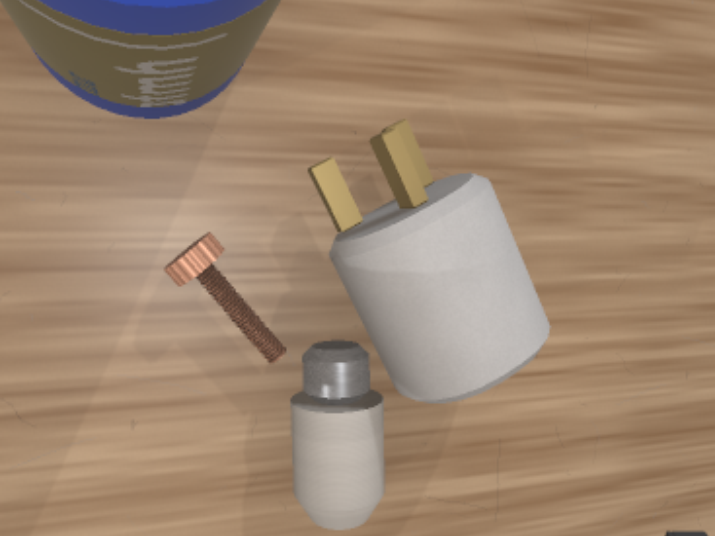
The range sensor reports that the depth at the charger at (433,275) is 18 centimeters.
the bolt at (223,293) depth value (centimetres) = 20
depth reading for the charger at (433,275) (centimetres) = 18
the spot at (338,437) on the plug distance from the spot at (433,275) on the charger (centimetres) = 6
